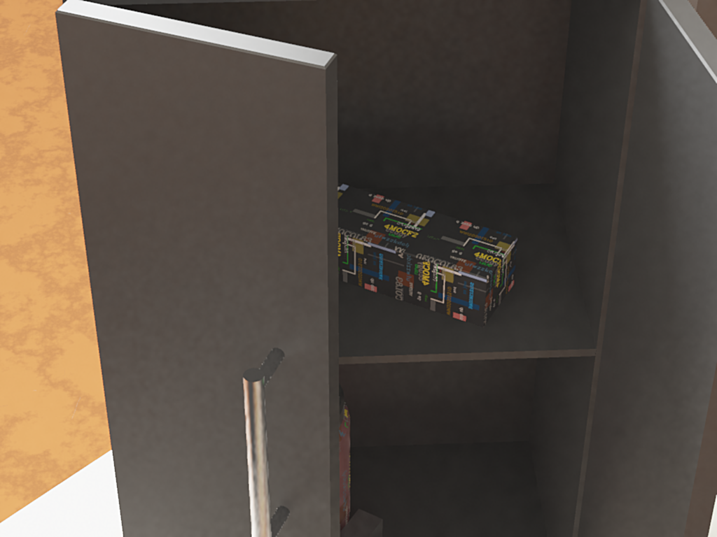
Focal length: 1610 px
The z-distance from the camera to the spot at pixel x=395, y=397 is 1183mm.
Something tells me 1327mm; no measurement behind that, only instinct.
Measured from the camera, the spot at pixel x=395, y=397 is 1183mm away.
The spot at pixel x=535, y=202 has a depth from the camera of 1052mm.
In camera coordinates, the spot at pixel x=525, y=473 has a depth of 1191mm.
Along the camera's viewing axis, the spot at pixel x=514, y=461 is 1201mm out.
